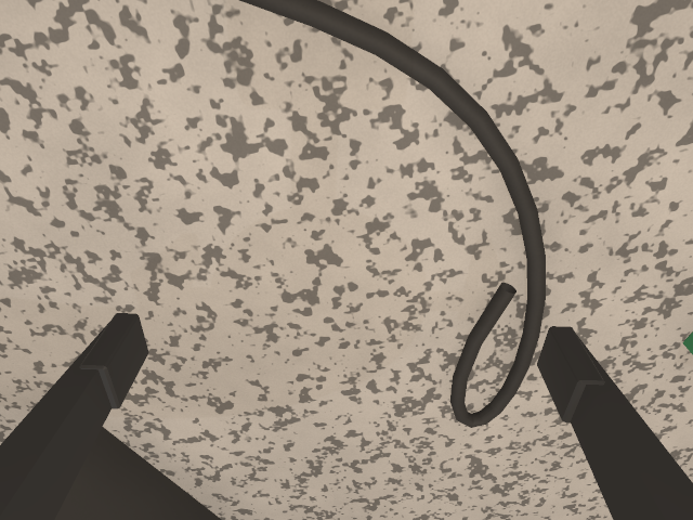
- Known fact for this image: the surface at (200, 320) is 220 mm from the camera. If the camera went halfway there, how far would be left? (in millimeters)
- 110 mm.
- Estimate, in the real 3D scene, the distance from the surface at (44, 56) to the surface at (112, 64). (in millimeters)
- 21 mm.
